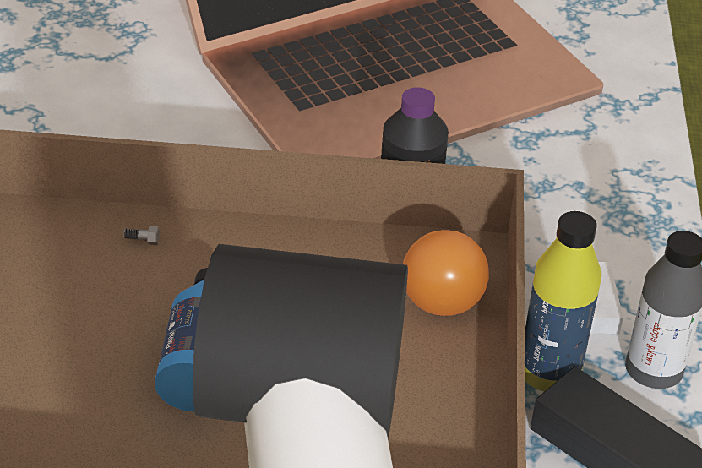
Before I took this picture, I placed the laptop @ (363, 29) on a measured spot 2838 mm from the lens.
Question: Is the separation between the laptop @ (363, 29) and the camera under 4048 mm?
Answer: yes

